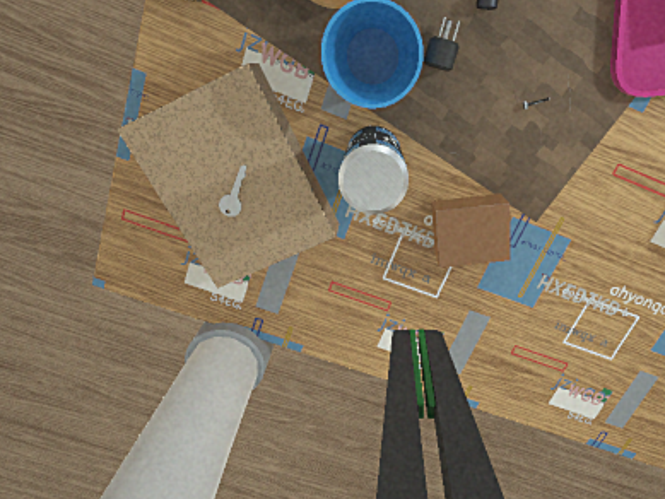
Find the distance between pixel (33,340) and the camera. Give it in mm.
1689 millimetres

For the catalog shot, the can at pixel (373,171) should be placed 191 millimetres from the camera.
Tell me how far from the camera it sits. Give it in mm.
367 millimetres

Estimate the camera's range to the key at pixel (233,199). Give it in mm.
472 millimetres

